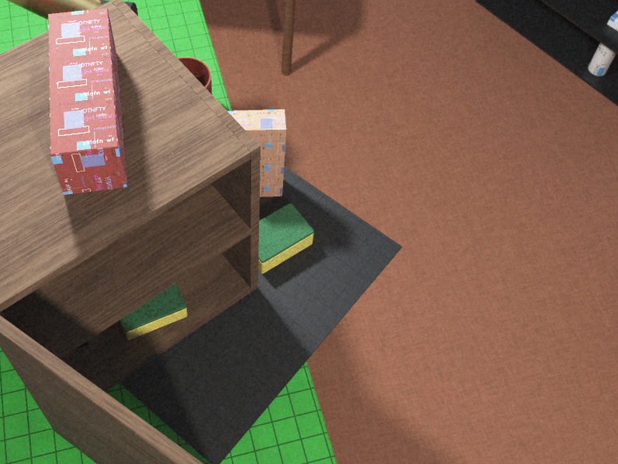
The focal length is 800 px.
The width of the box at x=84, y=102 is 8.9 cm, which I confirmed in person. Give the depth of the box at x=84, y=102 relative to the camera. 103.3 cm
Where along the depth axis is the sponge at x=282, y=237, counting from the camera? 146.9 cm
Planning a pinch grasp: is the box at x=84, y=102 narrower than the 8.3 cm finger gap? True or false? False
